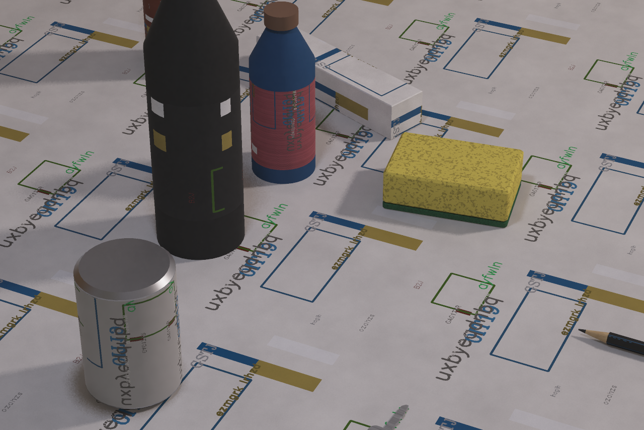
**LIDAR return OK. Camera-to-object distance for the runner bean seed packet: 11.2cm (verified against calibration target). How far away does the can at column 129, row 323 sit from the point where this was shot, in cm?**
113.8cm

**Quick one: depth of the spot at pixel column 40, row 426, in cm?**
117.4cm

